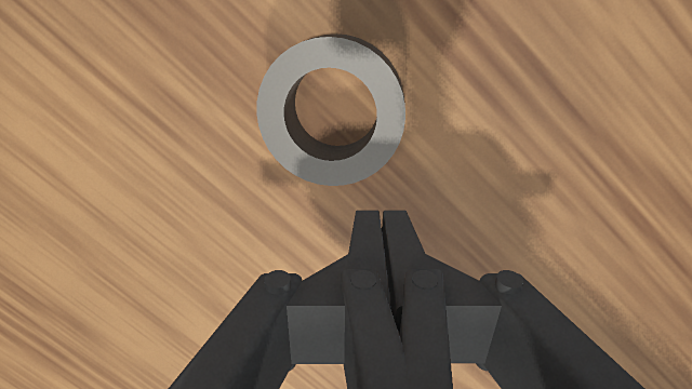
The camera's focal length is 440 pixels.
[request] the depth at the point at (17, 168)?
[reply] Approximately 193 mm.
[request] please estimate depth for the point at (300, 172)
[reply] Somewhere near 160 mm.
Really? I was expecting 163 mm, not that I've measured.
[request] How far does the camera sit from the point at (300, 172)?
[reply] Estimated at 160 mm.
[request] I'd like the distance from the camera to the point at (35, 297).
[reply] It's 221 mm away.
